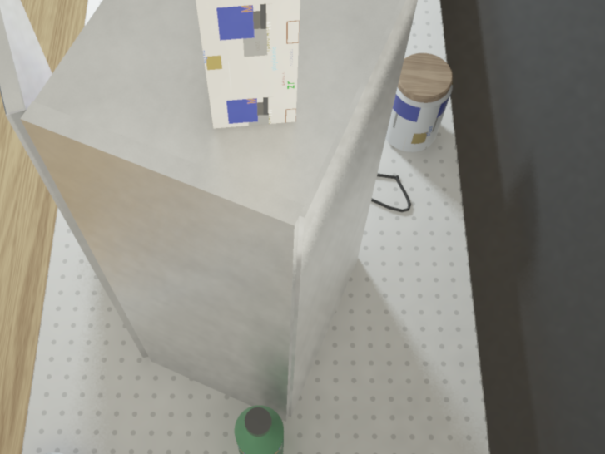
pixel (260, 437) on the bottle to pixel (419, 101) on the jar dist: 51 centimeters
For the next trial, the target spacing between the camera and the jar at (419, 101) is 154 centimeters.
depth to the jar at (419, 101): 109 centimeters
